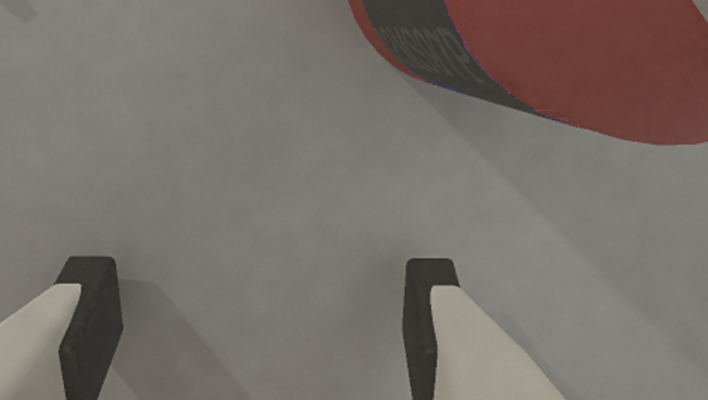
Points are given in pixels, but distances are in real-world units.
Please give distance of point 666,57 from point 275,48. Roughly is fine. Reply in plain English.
About 0.09 meters, straight-line.
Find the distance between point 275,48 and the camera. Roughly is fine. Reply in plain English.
The depth is 0.14 meters.
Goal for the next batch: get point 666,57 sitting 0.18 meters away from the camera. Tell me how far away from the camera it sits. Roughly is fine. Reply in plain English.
The depth is 0.06 meters.
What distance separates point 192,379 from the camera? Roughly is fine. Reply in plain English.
I'd estimate 0.15 meters.
